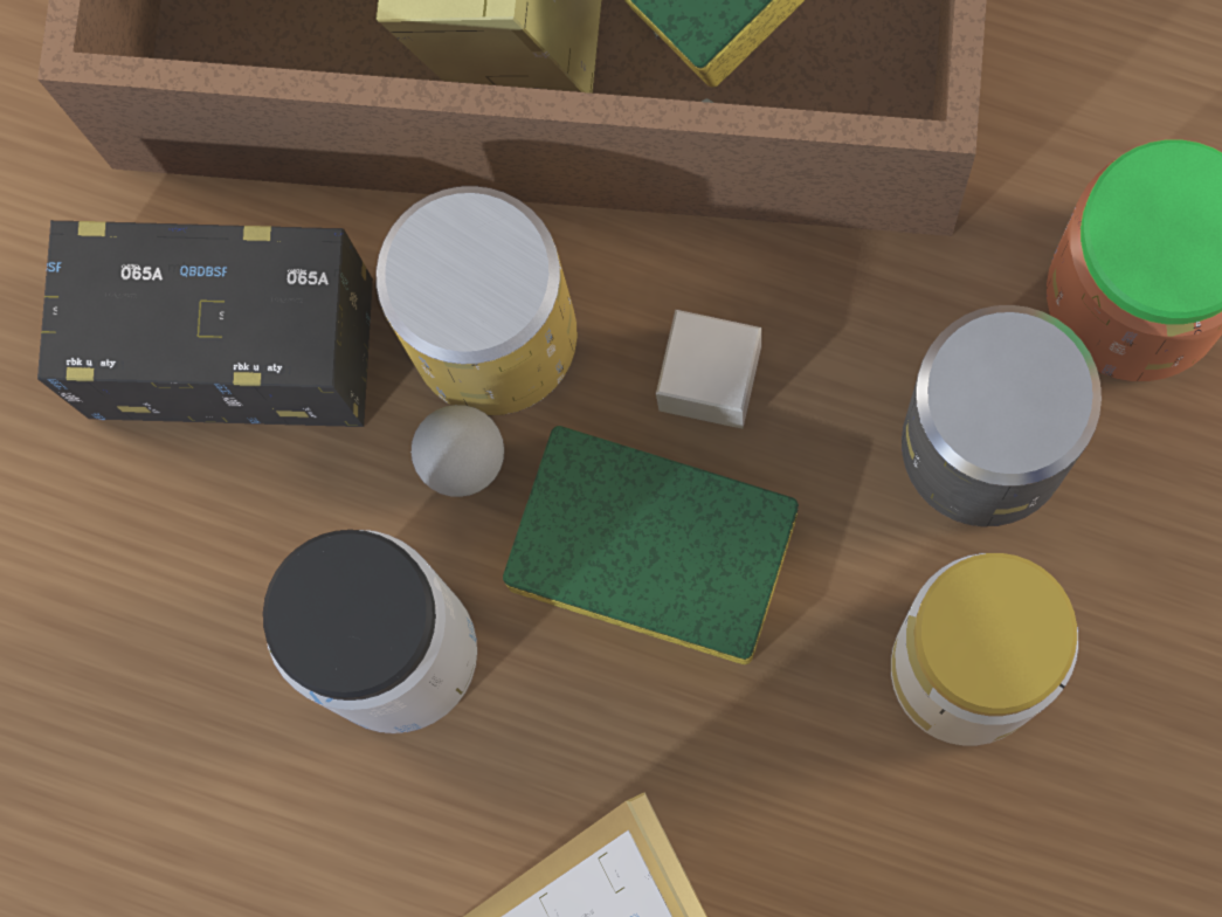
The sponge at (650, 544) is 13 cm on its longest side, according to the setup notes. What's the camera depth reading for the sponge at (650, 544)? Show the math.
Real span ≈ 13.0 cm (your figure)
Edges: (527, 505), (776, 583)
Span in the image = sqrt((776 - 527)^2 + (583 - 505)^2) = 261 px
Focal length ≈ 2490 px
Distance from the camera = focal length * real span / span in the image = 2490 * 13.0 / 261 = 124.0 cm
